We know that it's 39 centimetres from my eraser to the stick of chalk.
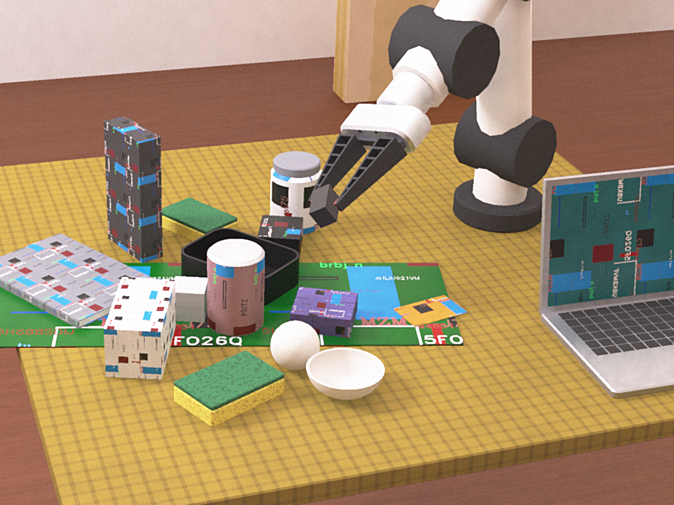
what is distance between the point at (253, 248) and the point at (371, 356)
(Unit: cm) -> 21 centimeters.
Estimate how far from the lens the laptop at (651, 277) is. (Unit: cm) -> 187 centimeters.
